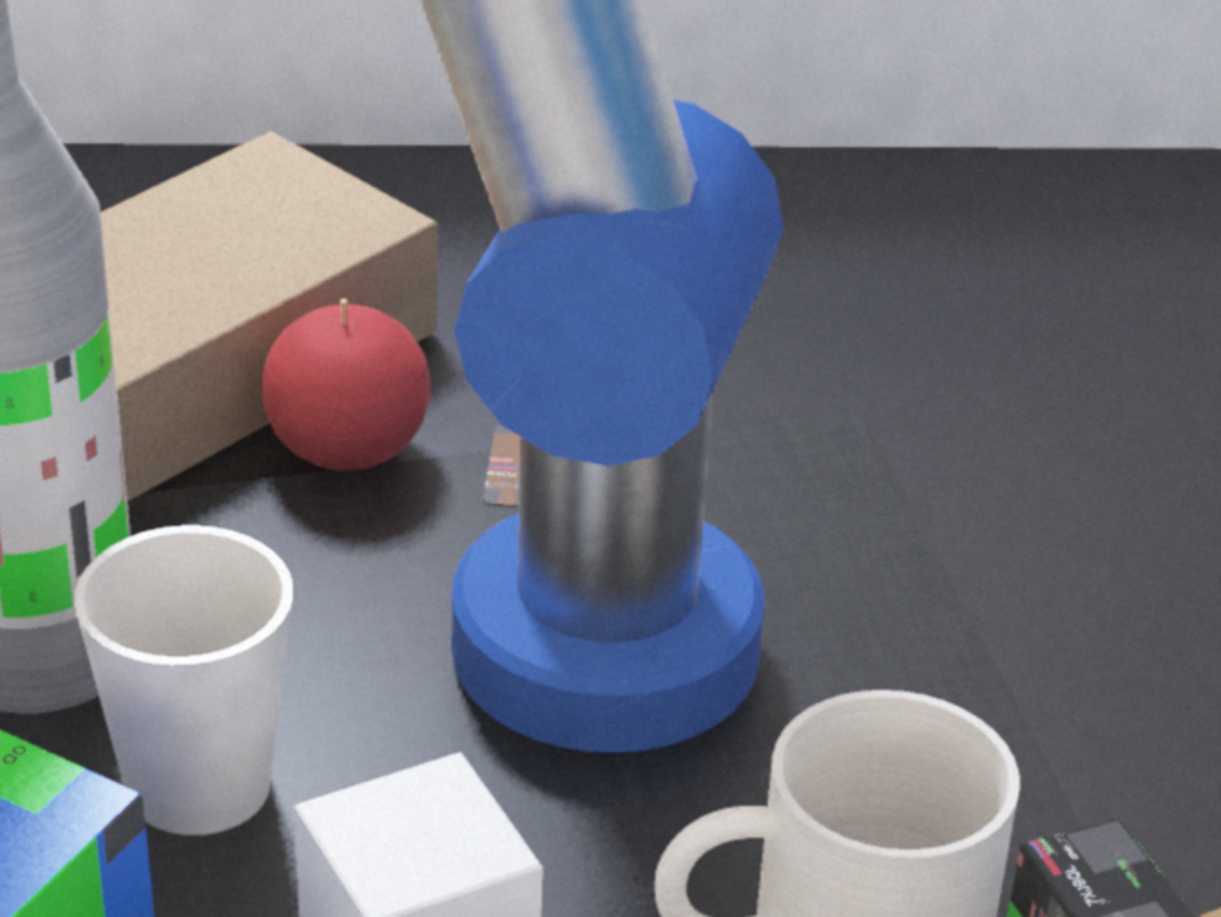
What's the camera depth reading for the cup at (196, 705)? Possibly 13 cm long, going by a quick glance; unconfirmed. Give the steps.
True span ≈ 10.5 cm
Edge pixels: (182, 528), (182, 832)
Span in the image = 832 − 528 = 304 px
Focal length ≈ 2910 px
Depth = focal length × true span / span in the image = 2910 × 10.5 / 304 = 100.5 cm
